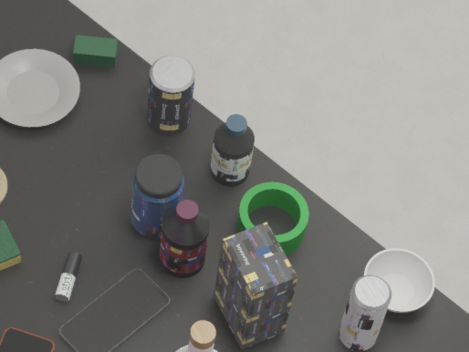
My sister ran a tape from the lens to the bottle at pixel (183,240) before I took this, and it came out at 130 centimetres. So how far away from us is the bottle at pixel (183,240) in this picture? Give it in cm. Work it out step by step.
Depth ≈ 130.0 cm (given)
No estimate is needed, so the answer is 130.0 cm.
